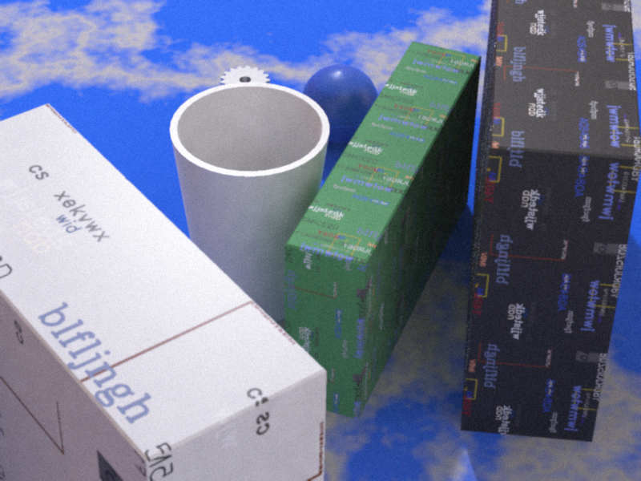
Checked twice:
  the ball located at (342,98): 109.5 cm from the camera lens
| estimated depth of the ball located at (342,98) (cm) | 109.5 |
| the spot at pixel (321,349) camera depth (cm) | 90.3 |
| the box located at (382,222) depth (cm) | 88 |
